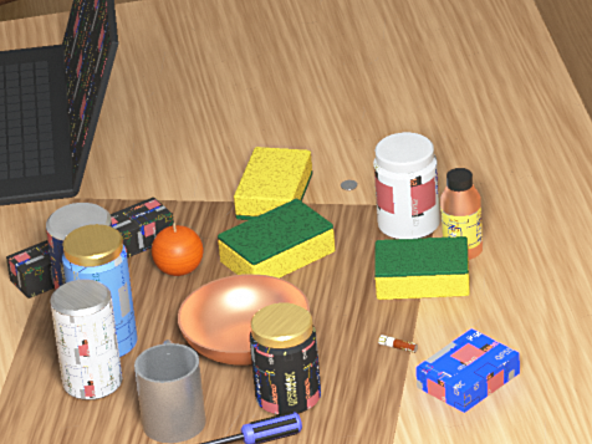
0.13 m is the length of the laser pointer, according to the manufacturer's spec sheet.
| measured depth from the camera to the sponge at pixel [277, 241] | 3.54 m. |
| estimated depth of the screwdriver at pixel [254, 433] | 3.29 m. |
